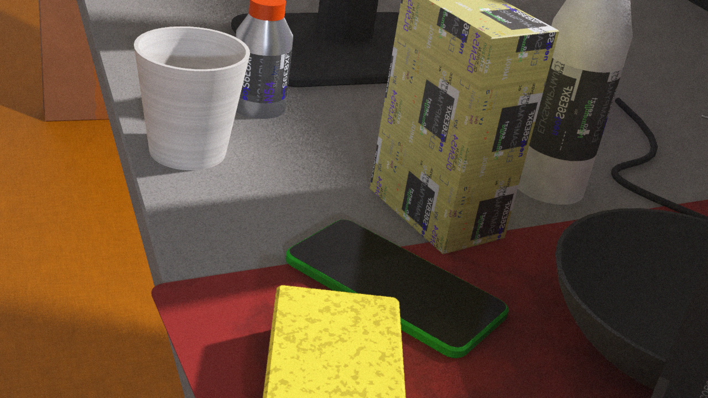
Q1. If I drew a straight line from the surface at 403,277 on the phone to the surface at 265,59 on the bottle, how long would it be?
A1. ~25.7 cm.

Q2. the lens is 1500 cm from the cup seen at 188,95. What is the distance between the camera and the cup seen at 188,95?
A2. Roughly 65.4 cm. The 1500 cm figure must have the wrong number or unit.

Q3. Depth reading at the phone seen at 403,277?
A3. ~59.8 cm.

